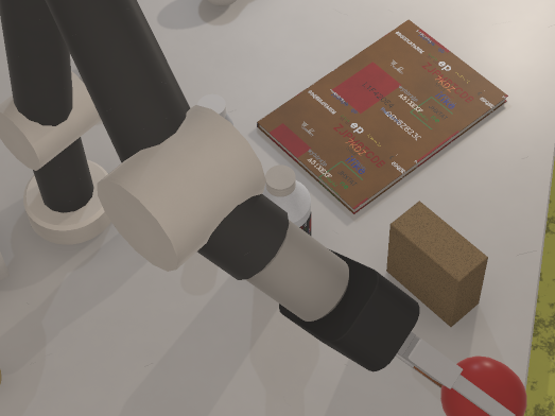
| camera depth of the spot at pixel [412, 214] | 1204 millimeters |
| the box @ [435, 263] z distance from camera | 1173 millimeters |
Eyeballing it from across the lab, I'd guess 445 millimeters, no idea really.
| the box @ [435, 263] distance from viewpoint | 1173 millimeters |
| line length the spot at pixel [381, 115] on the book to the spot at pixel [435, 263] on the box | 267 millimeters |
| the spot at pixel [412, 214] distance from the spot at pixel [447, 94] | 246 millimeters |
